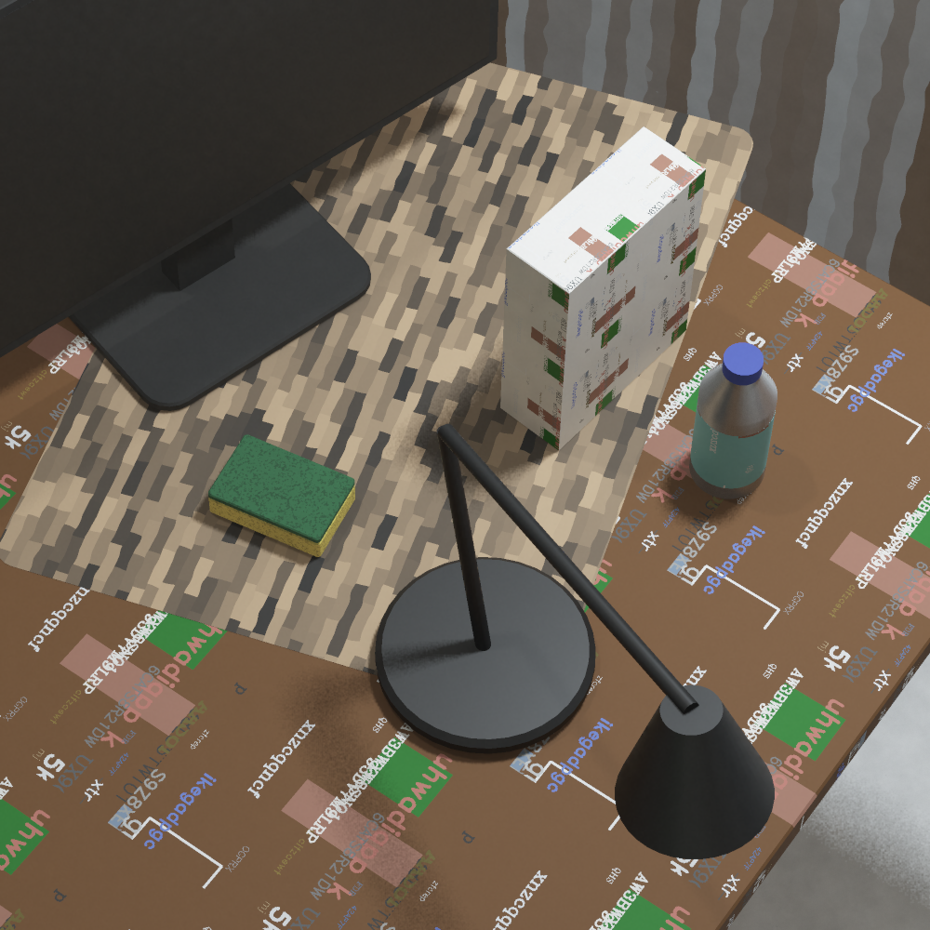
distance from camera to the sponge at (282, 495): 2.32 m
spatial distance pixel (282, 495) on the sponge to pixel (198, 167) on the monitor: 0.26 m
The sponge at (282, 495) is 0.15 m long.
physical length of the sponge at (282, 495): 0.15 m
